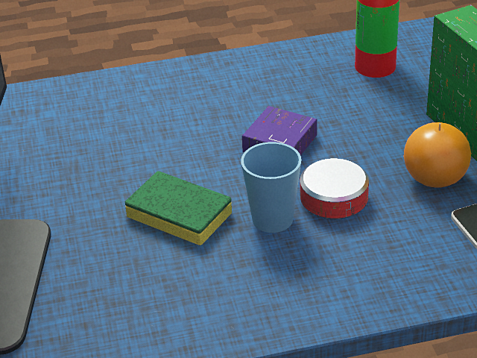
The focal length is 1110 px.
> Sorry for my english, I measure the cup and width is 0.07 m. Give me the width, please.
0.07 m
